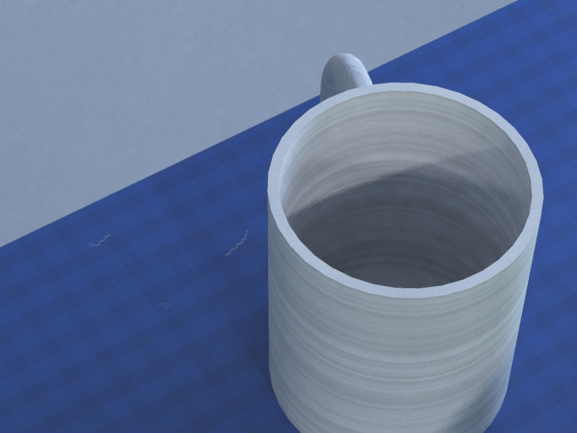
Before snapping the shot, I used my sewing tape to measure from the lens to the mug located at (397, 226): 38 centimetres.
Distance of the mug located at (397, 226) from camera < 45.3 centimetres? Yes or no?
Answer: Yes.
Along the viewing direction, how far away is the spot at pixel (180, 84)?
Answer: Around 118.2 centimetres.
